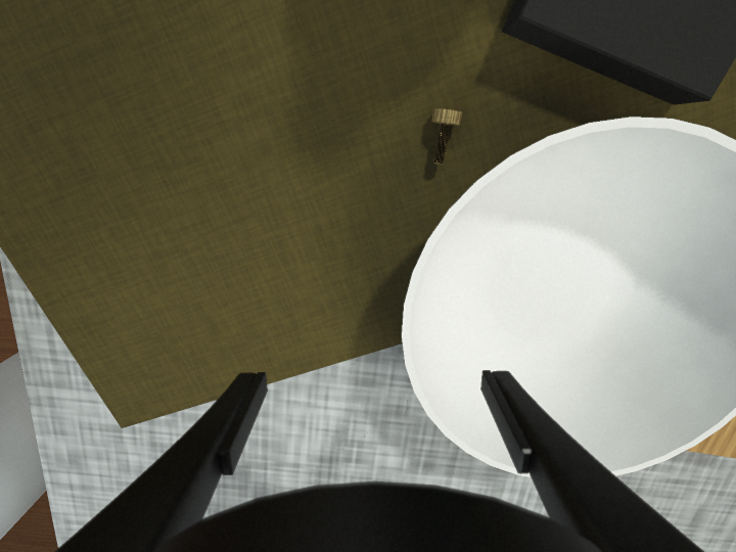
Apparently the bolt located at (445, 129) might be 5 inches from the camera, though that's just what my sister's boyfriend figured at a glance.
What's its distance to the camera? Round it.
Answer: Approx. 6 inches.
